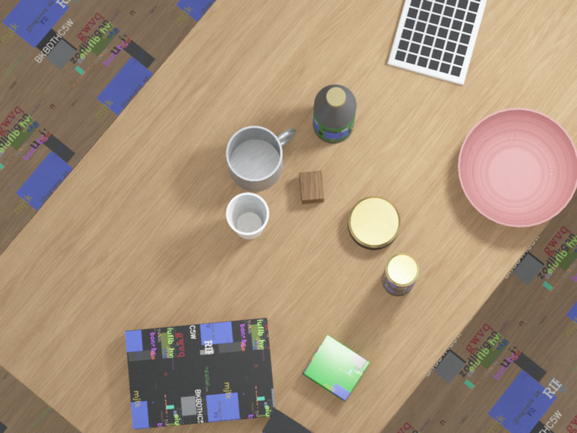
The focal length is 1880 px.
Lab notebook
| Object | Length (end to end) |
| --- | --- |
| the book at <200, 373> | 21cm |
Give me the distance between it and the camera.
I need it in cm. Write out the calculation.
Real size = 21.0 cm, as given
Endpoints: (129, 380), (271, 366)
Size in pixels = √((271 - 129)² + (380 - 366)²) = 143 px
Depth = focal length · real size / size in pixels = 1880 · 21.0 / 143 = 276.1 cm
